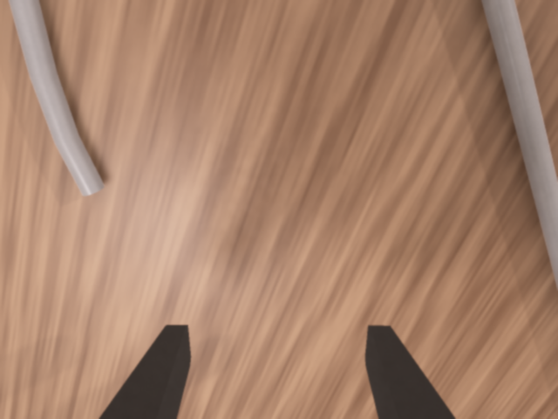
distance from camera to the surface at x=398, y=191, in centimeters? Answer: 11.7
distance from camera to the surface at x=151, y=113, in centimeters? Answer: 11
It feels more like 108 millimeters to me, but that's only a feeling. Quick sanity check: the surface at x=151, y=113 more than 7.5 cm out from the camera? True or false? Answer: True.
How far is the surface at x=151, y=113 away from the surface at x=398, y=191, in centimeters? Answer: 6.7
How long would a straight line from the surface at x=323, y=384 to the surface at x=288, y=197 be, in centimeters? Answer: 6.7
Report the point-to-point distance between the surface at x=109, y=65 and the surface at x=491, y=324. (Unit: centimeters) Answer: 12.9
